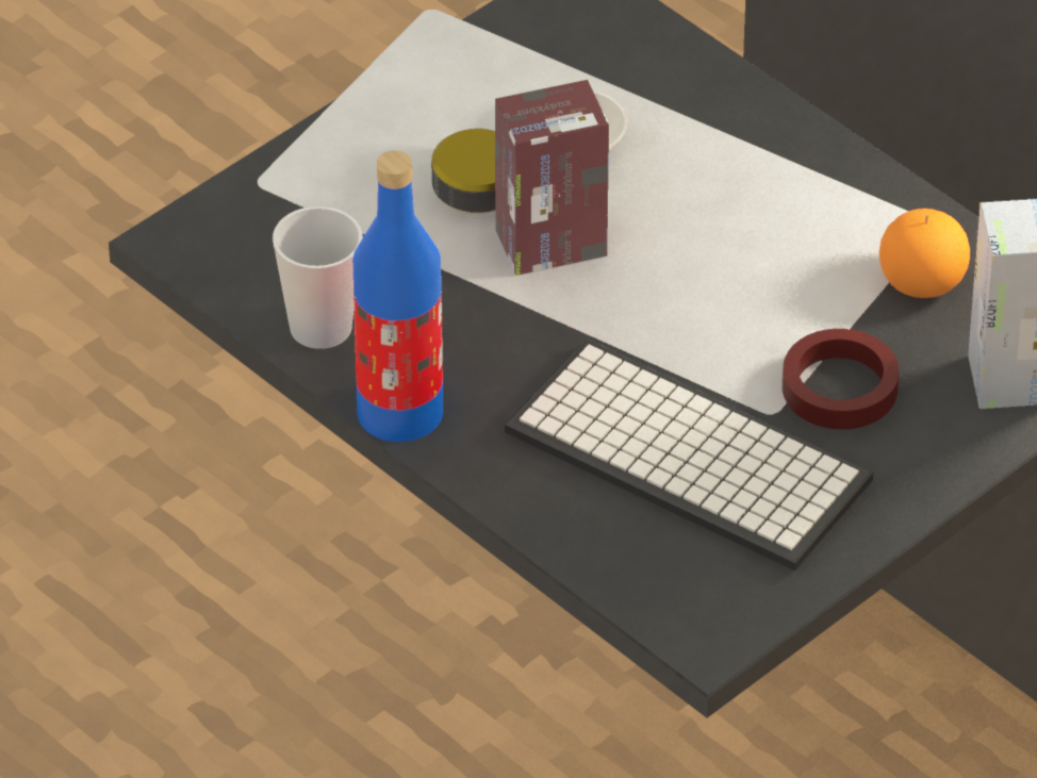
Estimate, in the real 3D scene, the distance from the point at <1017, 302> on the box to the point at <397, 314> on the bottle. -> 54cm.
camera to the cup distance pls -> 485cm.
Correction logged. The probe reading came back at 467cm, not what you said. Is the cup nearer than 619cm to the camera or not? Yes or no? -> Yes.
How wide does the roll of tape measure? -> 10cm.
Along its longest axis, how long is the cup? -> 12cm.
